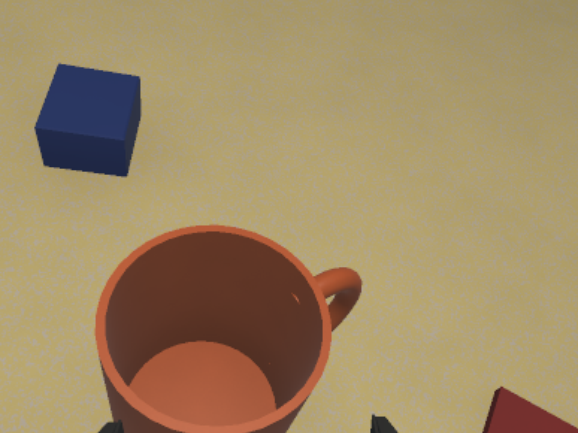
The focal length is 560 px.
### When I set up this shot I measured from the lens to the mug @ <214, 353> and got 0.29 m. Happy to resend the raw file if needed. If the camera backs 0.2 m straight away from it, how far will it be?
0.49 m.

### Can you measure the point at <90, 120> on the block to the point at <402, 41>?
Roughly 0.294 m.

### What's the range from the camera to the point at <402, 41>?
Roughly 0.507 m.

